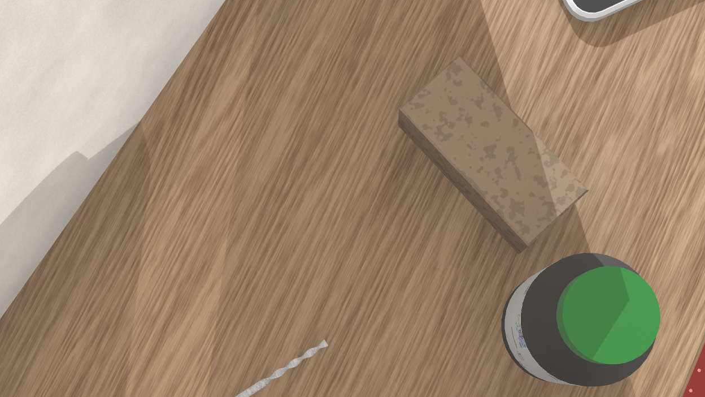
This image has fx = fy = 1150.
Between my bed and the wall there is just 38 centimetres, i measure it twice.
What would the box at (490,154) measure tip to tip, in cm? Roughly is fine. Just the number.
7
